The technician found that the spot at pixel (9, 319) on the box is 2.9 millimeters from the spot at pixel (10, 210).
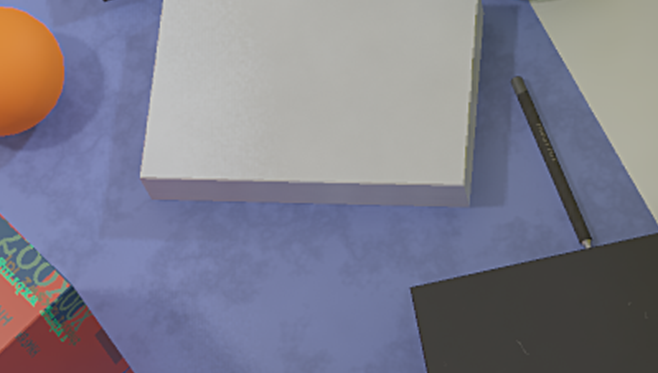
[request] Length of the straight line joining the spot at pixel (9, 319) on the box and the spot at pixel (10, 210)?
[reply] Roughly 217 millimeters. The 2.9 millimeters figure must have the wrong number or unit.
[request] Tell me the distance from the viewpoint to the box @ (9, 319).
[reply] around 1120 millimeters
